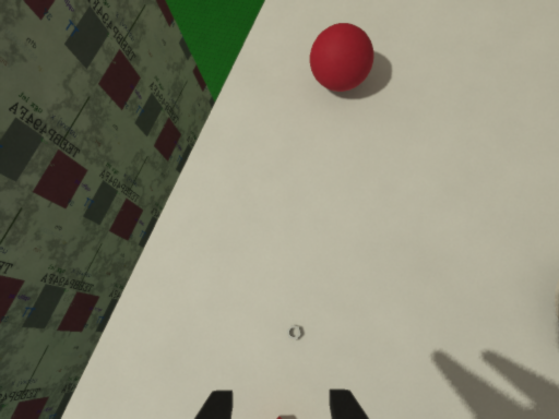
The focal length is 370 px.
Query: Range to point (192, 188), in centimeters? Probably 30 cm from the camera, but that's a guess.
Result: ~33.9 cm.
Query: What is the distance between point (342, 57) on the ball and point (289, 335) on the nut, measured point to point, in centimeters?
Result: ~22.6 cm.
